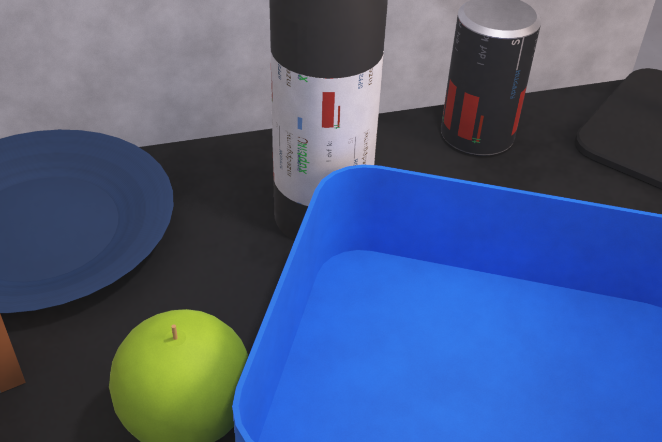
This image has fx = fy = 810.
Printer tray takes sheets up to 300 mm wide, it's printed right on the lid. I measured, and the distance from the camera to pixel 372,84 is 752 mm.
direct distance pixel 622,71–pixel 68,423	1237 mm.
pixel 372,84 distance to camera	752 mm.
